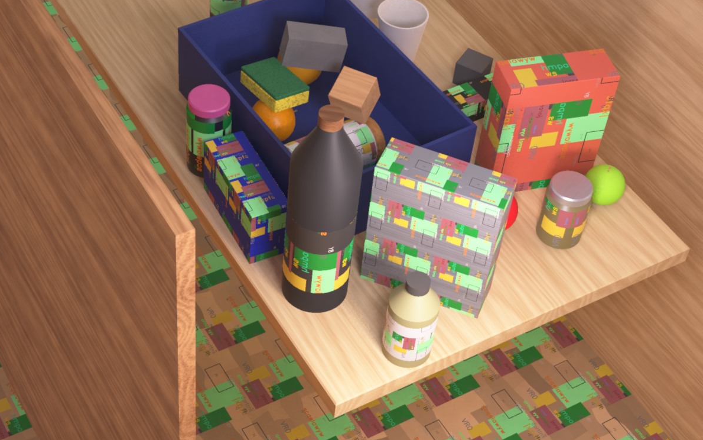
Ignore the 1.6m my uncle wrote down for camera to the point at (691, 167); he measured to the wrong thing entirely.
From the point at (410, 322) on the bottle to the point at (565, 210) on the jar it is 0.31m.
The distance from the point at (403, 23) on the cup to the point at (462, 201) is 0.57m.
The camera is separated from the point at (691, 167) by 2.18m.
